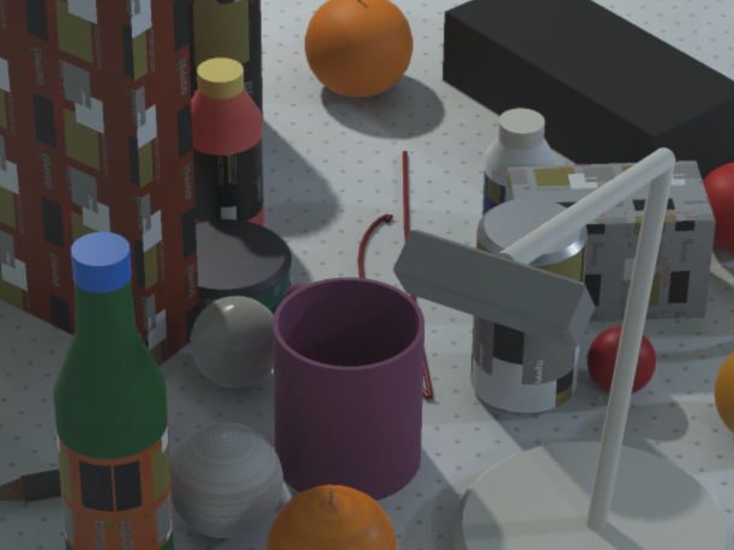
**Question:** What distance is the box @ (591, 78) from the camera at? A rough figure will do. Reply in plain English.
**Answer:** The box @ (591, 78) sits about 175 cm away.

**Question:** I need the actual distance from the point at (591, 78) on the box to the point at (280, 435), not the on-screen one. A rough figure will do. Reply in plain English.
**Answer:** Just about 41 cm.

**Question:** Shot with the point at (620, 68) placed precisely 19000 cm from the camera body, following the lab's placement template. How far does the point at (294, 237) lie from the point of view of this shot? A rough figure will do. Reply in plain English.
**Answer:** It's 170 cm away.

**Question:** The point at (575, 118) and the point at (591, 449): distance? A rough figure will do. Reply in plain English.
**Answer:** The distance is about 33 cm.

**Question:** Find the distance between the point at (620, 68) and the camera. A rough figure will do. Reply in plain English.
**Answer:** It looks closer to 177 cm, so I'd double-check that 19000 cm.

